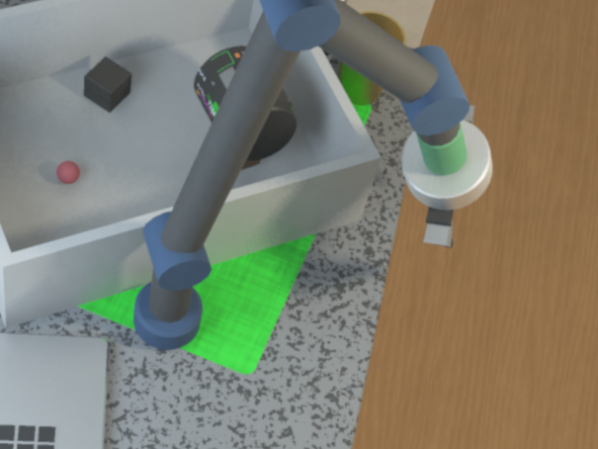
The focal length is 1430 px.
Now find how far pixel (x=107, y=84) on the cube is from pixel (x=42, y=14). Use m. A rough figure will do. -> Somewhere around 0.1 m.
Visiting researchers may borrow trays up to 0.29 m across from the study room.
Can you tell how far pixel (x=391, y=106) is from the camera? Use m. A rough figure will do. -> That's 1.7 m.
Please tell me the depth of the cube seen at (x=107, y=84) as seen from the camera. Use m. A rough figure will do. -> Close to 1.6 m.
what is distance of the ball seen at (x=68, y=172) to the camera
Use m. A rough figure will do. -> It's roughly 1.5 m from the lens.
